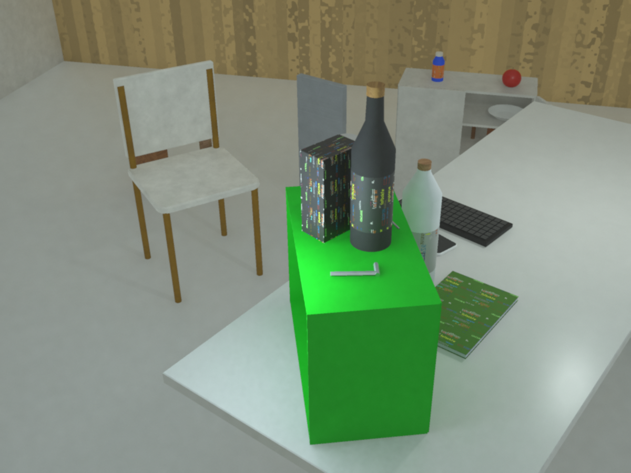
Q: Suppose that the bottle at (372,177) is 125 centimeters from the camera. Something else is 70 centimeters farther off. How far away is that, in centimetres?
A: 195
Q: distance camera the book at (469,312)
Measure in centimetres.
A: 164
